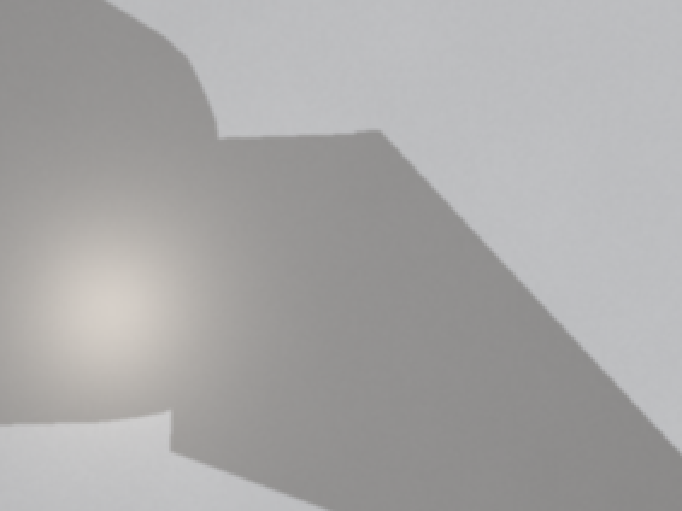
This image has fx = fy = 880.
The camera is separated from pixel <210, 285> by 9.6 cm.
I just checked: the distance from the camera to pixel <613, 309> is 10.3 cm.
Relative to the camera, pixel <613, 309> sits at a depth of 10.3 cm.
